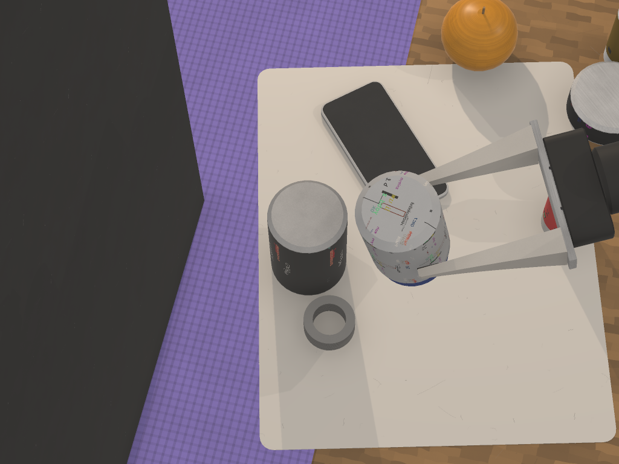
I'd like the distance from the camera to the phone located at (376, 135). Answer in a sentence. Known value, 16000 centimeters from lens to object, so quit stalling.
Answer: That 16000 centimeters doesn't fit this picture. I'd estimate 138.8 centimeters.
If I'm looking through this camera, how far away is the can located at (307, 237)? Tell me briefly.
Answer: Looks like 122.8 centimeters.
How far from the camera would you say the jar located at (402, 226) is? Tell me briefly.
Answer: Maybe 100.1 centimeters.
